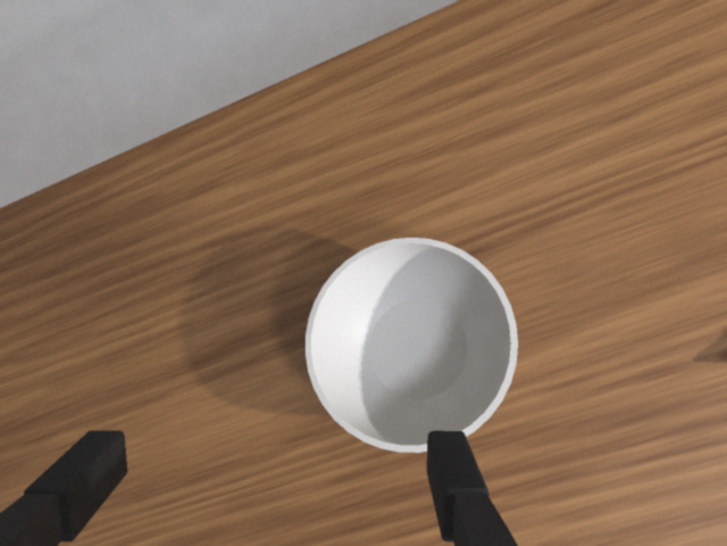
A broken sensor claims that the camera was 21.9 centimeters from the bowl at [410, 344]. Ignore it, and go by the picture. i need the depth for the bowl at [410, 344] In camera coordinates, the bowl at [410, 344] has a depth of 26.9 centimeters.
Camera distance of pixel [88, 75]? The range from the camera to pixel [88, 75] is 136.9 centimeters.
